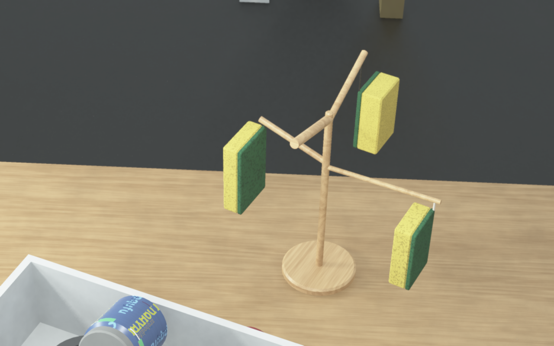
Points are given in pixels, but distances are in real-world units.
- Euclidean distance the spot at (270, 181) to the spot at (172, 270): 0.8 ft
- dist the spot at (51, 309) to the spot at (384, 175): 6.1 ft
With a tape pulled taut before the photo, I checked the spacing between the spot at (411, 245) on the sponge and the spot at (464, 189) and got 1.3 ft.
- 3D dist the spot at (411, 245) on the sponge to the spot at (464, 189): 1.3 ft
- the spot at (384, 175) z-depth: 11 ft
